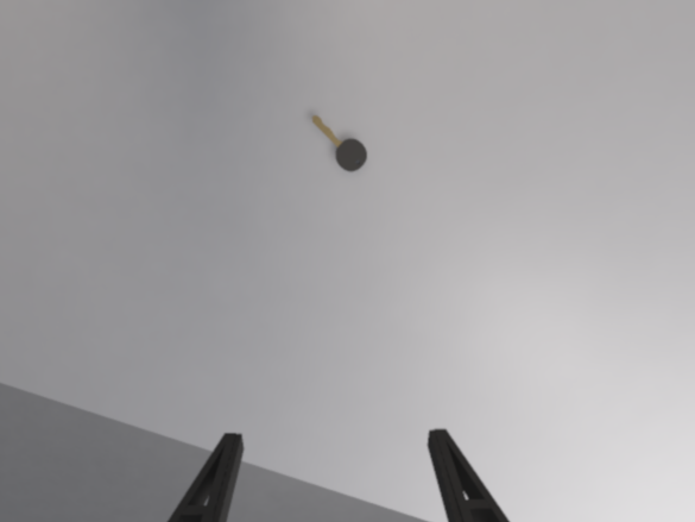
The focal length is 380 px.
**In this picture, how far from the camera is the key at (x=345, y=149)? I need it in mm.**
Roughly 335 mm

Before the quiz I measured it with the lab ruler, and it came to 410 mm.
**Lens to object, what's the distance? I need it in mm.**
410 mm

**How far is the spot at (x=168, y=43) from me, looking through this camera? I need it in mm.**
Roughly 366 mm

